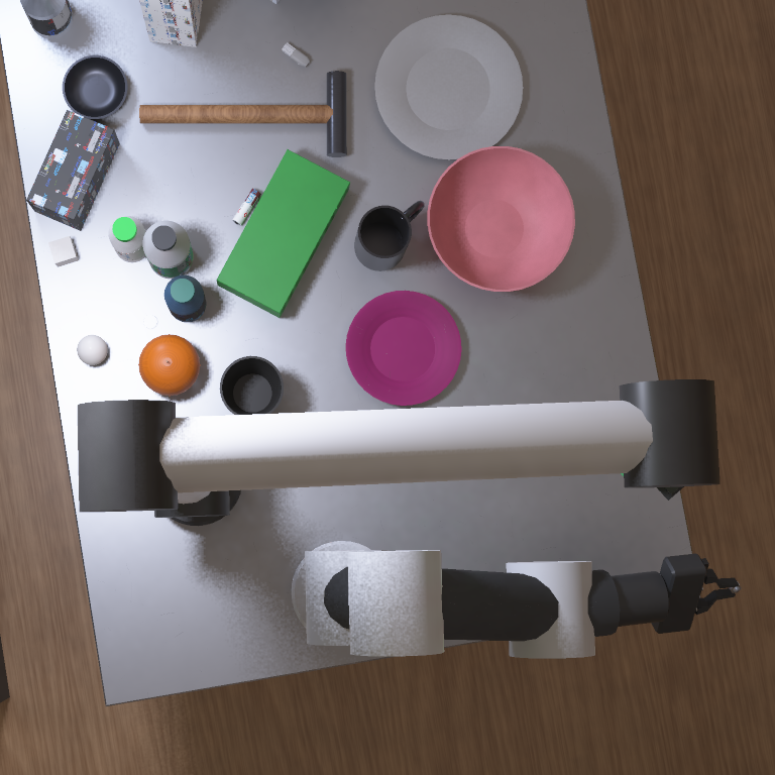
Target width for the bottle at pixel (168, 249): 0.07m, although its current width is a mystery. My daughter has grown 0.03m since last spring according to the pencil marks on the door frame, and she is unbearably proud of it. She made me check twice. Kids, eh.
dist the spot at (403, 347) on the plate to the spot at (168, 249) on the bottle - 0.34m.
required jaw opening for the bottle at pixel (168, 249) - 0.06m.
